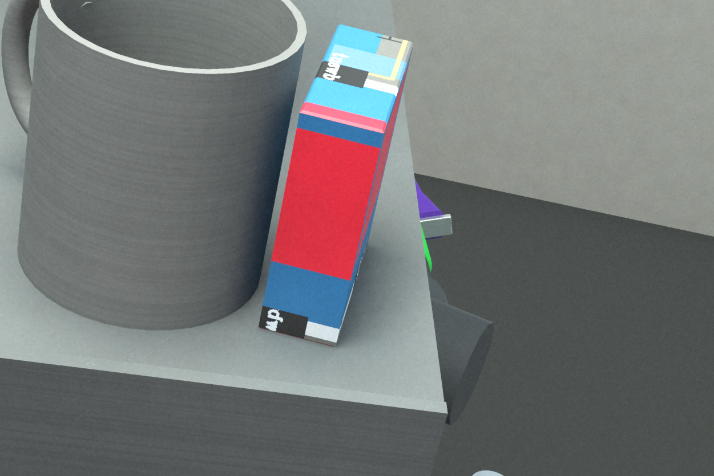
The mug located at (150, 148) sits 20 inches from the camera.
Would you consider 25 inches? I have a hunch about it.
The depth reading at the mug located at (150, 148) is 20 inches.
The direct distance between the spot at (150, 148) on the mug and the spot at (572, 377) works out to 114 inches.
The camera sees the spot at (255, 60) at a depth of 22 inches.
